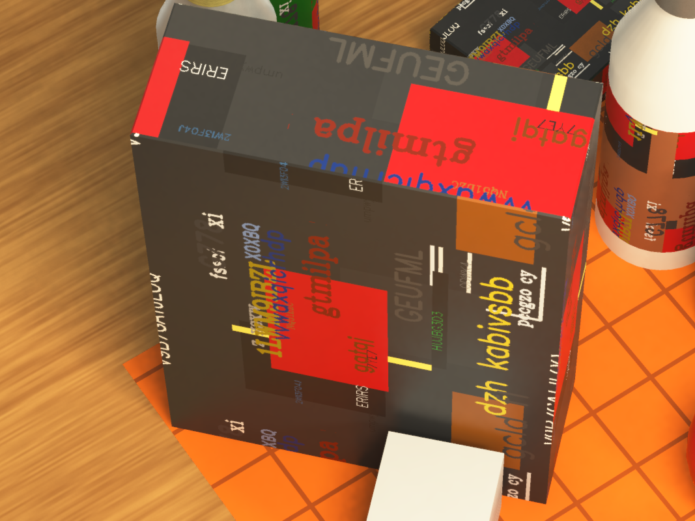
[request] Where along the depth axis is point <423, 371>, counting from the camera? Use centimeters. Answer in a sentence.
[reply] Measured from the camera, point <423, 371> is 120.1 centimetres away.
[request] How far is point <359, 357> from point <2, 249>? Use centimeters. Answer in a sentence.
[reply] The straight-line distance between point <359, 357> and point <2, 249> is 21.7 centimetres.
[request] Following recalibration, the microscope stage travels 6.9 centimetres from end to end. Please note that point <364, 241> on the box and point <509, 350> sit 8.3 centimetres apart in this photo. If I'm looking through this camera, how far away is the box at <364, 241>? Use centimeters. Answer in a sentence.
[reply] The camera depth at the box at <364, 241> is 112.8 centimetres.
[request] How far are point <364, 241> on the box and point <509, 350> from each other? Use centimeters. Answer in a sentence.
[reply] The vector from point <364, 241> on the box to point <509, 350> has a length of 8.3 centimetres.
